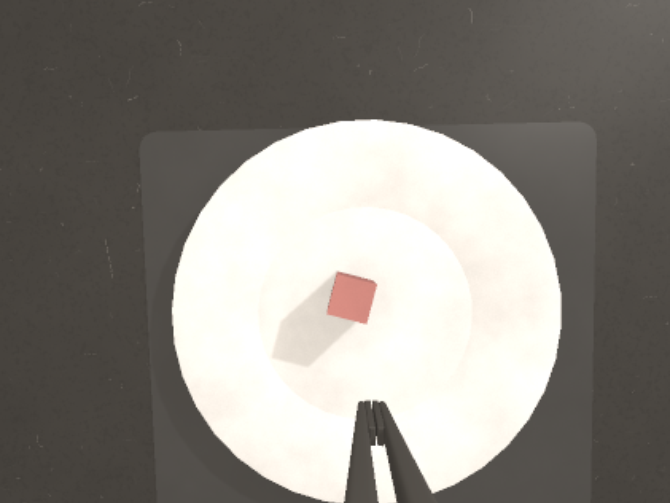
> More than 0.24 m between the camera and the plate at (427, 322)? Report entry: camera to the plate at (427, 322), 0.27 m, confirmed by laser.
yes
